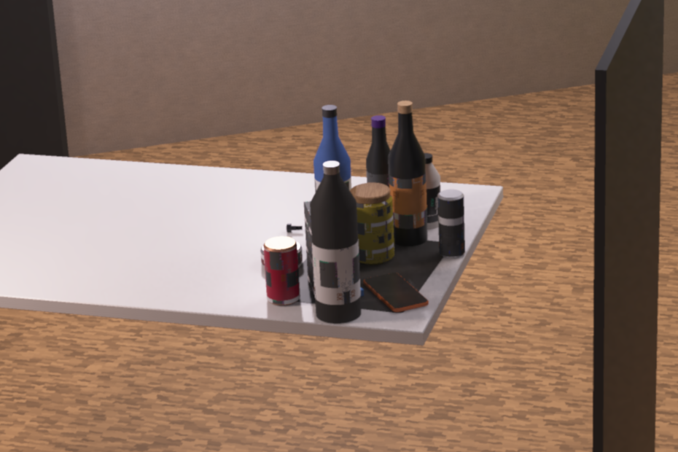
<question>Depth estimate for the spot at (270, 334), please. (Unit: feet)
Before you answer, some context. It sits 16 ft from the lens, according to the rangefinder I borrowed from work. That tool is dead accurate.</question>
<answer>16 ft</answer>
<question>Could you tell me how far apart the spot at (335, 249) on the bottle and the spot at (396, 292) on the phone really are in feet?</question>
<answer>approx. 0.6 ft</answer>
